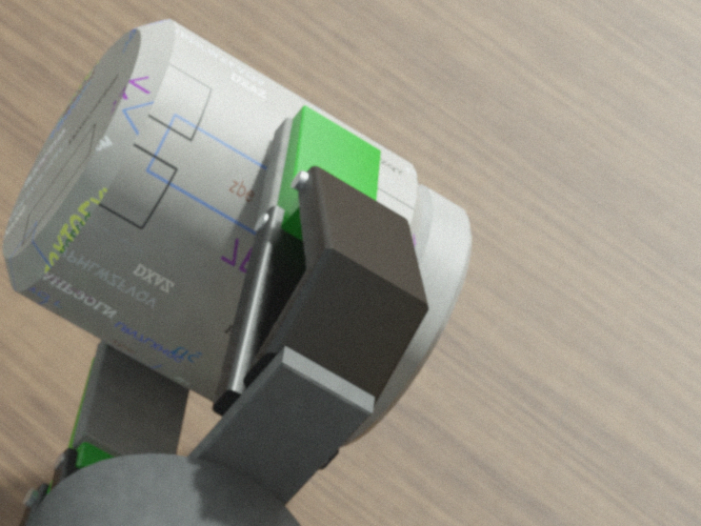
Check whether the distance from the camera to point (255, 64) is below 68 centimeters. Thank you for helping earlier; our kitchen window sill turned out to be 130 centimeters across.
no
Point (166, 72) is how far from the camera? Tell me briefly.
About 67 centimeters.
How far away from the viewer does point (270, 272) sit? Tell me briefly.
62 centimeters or so.
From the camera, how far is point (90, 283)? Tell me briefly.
The depth is 67 centimeters.
